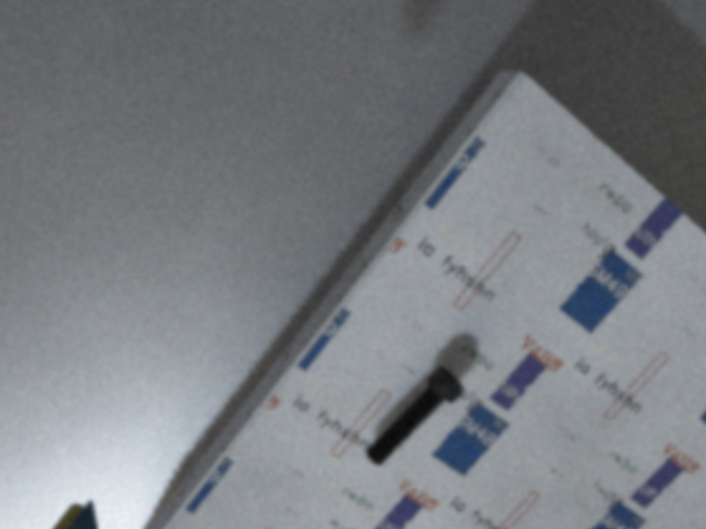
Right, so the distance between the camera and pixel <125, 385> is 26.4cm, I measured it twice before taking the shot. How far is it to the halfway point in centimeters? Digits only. 13.2
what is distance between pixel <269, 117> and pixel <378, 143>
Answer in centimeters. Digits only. 3.5
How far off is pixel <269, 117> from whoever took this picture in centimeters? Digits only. 23.7
